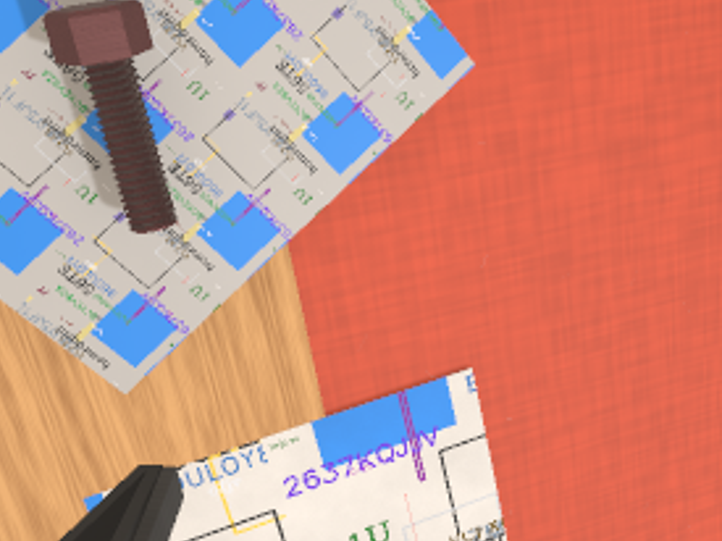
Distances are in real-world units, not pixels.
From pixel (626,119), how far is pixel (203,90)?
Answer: 22.6 centimetres
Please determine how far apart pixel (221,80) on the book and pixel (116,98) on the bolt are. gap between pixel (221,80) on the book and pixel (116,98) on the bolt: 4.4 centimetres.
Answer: 4.4 centimetres
